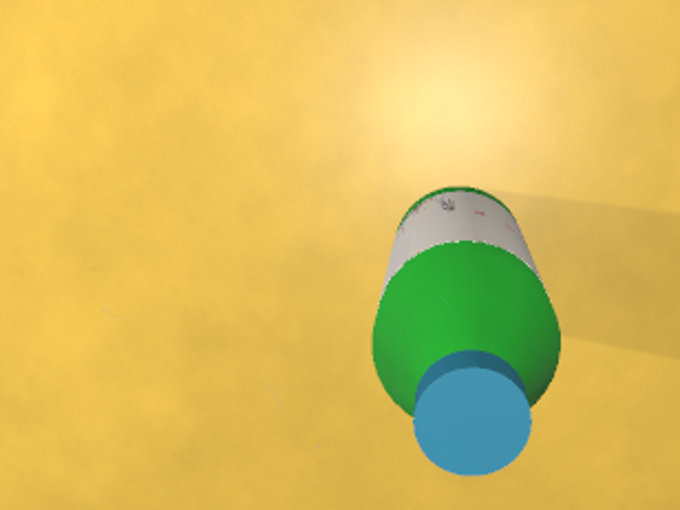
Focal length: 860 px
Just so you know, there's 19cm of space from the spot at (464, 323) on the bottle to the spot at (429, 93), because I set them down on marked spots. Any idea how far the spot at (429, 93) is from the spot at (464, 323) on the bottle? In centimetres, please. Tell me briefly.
19cm

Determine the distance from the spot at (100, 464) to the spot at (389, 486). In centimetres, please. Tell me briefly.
It comes to 16.2cm.

